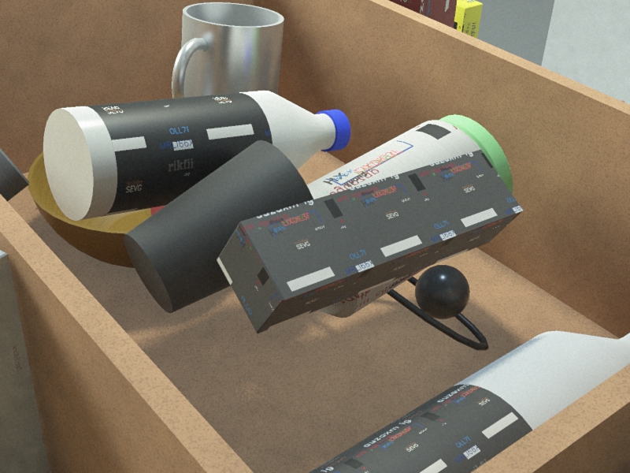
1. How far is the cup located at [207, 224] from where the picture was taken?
48 centimeters
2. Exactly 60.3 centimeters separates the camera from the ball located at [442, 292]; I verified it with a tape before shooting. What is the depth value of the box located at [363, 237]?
45 centimeters
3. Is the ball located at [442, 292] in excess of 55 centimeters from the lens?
yep
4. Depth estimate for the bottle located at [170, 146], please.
51 centimeters
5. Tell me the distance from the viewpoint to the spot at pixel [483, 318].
64.5 centimeters
